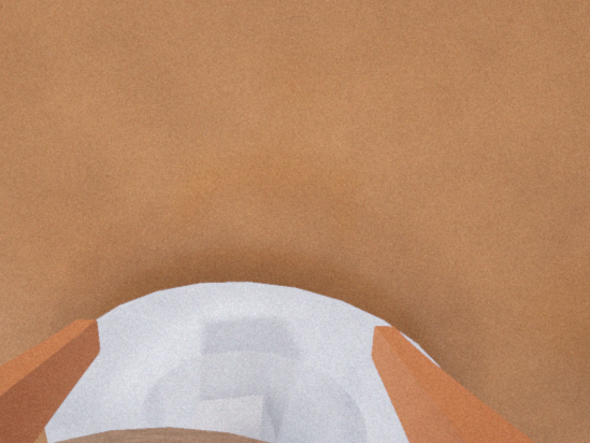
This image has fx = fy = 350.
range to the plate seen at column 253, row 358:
0.2 meters
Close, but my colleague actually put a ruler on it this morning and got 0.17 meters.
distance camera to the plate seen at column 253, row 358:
0.17 meters
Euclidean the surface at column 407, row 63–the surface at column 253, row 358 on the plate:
0.14 meters
